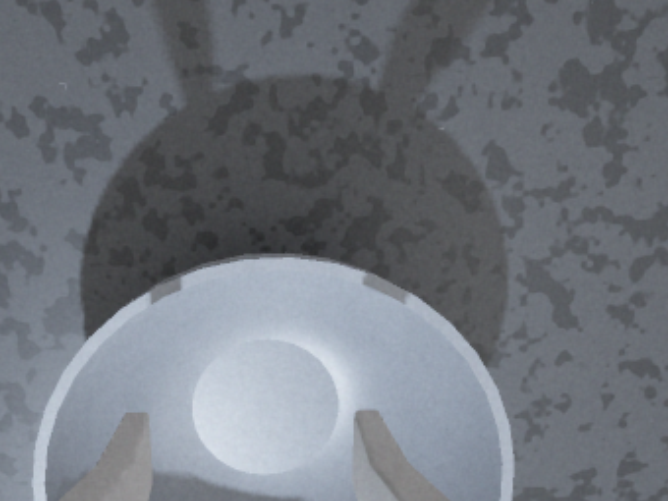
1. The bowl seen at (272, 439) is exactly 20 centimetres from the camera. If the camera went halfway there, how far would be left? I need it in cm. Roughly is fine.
10
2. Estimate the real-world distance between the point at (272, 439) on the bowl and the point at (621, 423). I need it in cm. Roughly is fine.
11
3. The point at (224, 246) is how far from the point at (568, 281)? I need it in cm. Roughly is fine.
10
